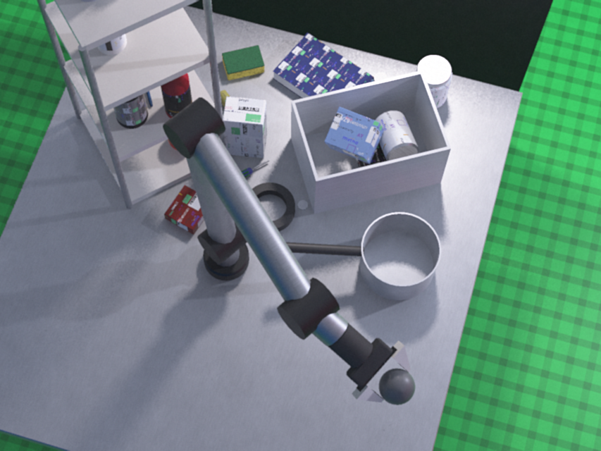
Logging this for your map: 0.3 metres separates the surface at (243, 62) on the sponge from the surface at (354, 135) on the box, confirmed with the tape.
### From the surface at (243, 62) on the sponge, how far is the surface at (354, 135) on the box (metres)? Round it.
0.3 metres

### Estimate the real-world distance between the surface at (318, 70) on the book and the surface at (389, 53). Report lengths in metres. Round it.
0.3 metres

